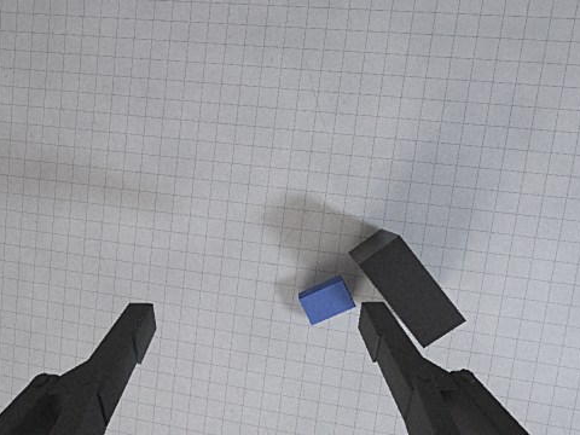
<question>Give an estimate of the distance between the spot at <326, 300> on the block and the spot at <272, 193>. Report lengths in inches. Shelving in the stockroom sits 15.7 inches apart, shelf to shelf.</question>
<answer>Close to 3.5 inches.</answer>
